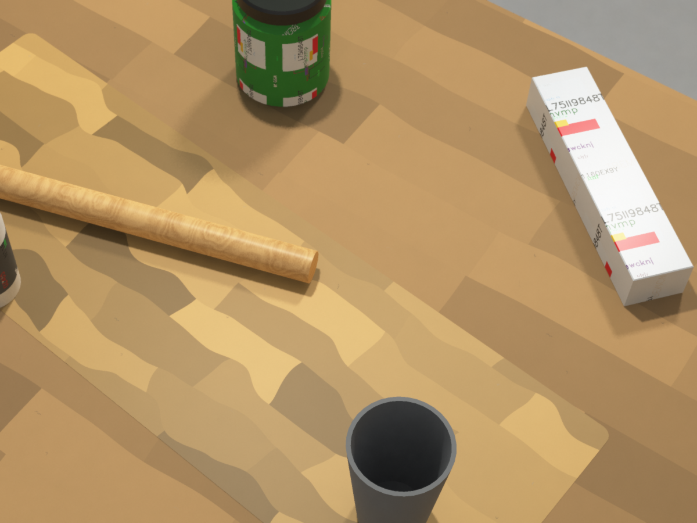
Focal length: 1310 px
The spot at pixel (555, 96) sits 1.04 m from the camera.
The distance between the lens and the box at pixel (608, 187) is 0.99 m.
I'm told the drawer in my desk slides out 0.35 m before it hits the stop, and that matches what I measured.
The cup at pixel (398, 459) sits 0.86 m from the camera.
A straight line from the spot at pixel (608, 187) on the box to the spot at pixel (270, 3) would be 0.29 m long.
